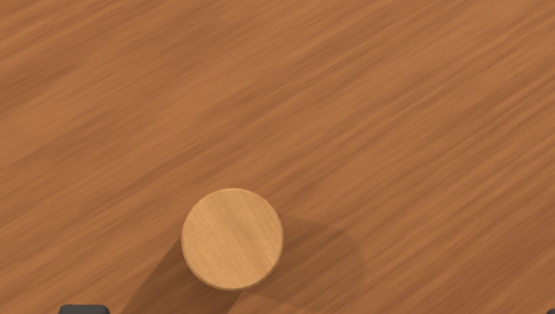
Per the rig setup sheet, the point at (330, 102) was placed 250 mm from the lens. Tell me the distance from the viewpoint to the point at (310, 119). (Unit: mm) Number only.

247

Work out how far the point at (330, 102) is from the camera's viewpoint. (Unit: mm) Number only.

250

